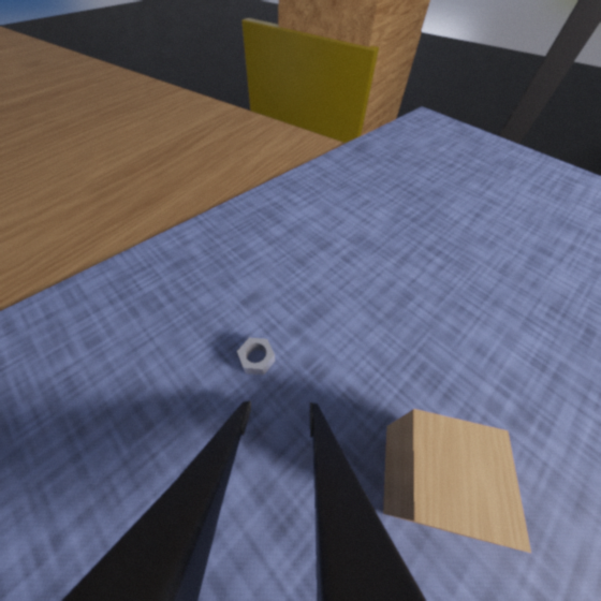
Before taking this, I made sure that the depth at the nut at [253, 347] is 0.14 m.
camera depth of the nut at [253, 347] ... 0.14 m
